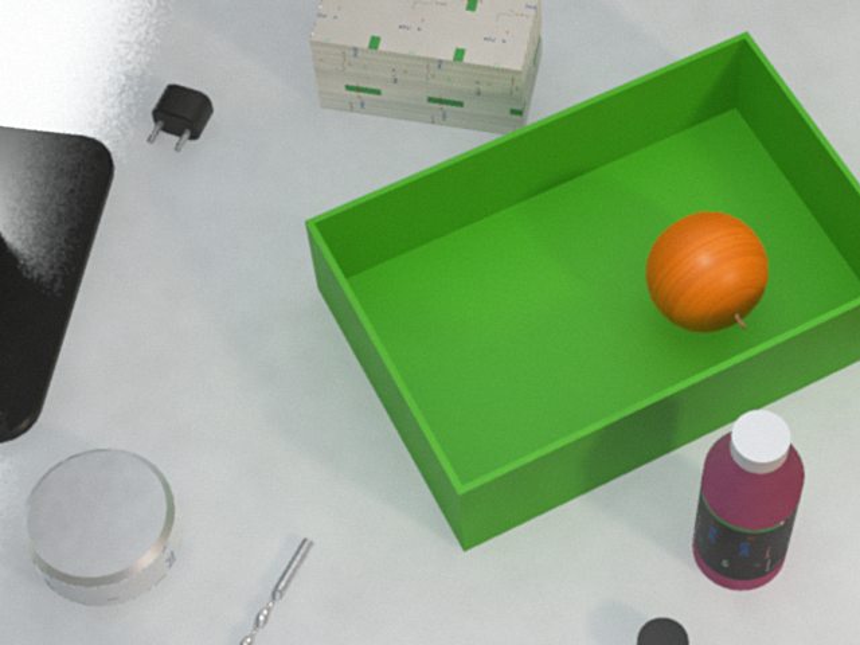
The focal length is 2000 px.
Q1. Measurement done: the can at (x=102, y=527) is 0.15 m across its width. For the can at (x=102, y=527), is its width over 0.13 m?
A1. Yep

